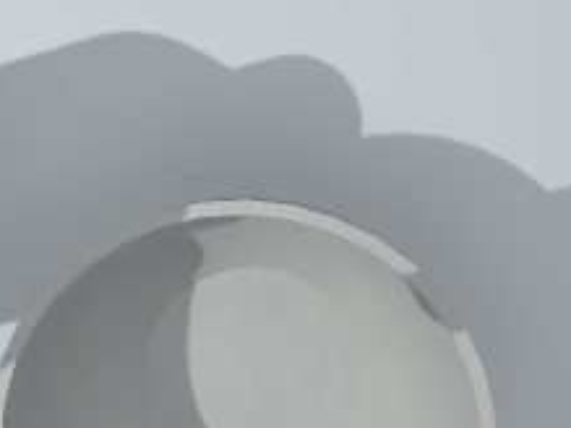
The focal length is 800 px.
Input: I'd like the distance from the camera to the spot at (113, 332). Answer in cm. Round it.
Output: 20
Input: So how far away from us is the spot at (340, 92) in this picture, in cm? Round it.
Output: 20
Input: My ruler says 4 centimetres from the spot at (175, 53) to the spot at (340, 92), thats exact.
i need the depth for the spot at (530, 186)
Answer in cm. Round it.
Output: 19
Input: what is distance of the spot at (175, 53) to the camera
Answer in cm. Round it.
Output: 19
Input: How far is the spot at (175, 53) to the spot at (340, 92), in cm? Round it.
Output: 4
